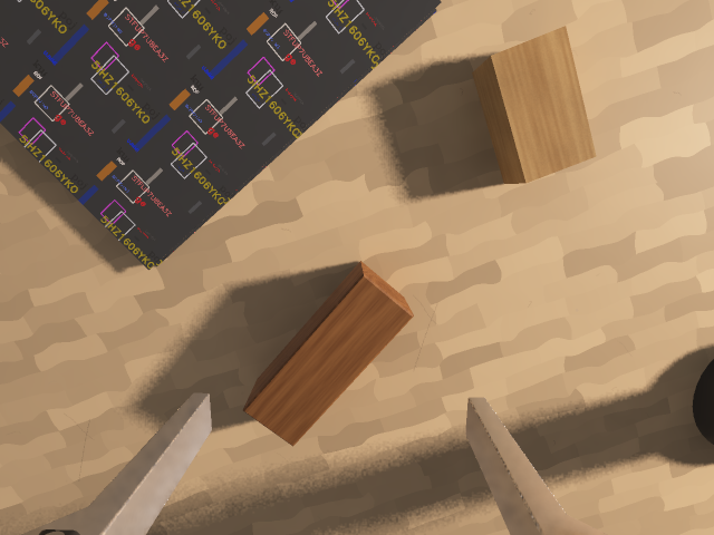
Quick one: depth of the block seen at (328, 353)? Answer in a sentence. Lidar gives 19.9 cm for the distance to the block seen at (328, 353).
The answer is 19.9 cm.
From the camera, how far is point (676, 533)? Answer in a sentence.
It's 27.5 cm away.
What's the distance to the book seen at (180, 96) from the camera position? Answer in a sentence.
It's 19.5 cm away.
